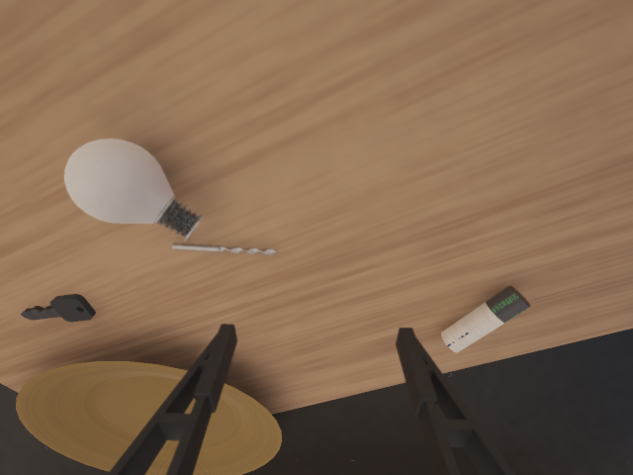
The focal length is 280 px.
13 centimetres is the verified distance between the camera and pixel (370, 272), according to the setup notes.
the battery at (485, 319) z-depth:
13 centimetres
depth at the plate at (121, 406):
19 centimetres
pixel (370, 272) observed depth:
13 centimetres
